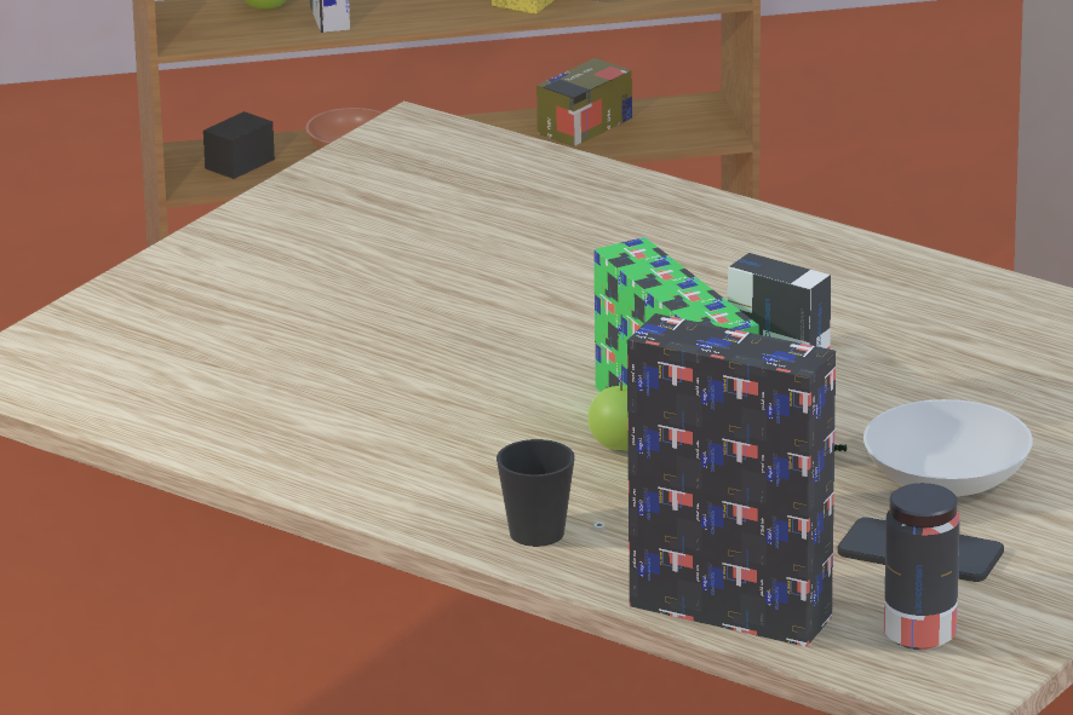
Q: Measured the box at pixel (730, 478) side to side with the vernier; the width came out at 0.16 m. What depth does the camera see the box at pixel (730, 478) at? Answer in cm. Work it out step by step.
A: True size ≈ 16.0 cm (as stated)
Edges: (629, 478), (834, 481)
Size in the image = √((834 − 629)² + (481 − 478)²) = 205 px
Focal length ≈ 4890 px
Distance from the camera = focal length × true size ÷ size in the image = 4890 × 16.0 ÷ 205 = 381.7 cm
